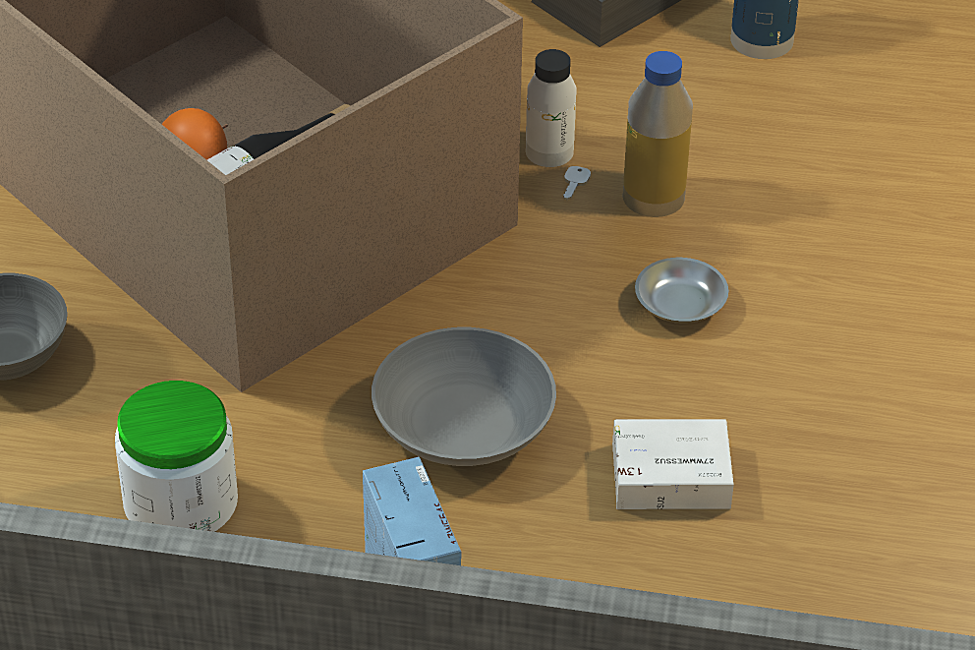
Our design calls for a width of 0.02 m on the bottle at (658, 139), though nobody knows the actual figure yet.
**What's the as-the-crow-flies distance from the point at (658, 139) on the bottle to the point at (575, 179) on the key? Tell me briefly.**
Somewhere around 0.11 m.

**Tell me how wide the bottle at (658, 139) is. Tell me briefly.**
I'd put it at 0.05 m.

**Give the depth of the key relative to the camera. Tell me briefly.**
Roughly 2.22 m from the viewpoint.

